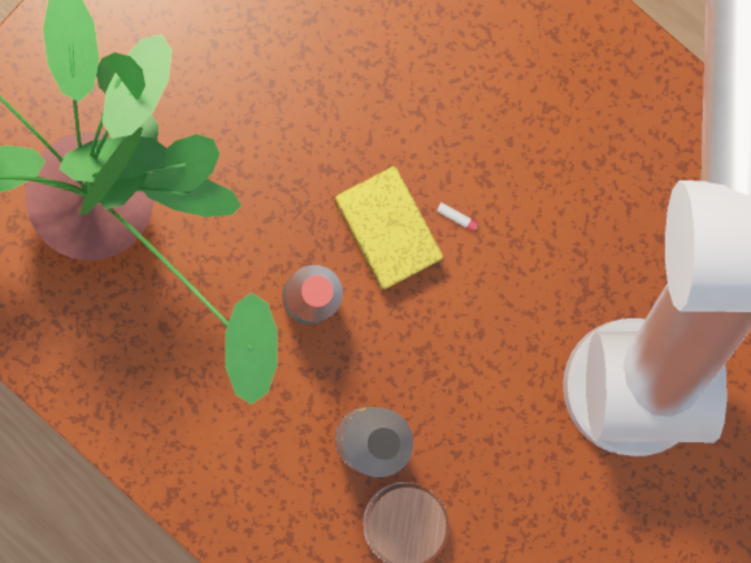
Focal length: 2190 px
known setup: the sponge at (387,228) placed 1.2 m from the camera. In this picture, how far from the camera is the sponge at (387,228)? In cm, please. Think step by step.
Depth ≈ 120.0 cm (as stated)
Answer: 120.0 cm
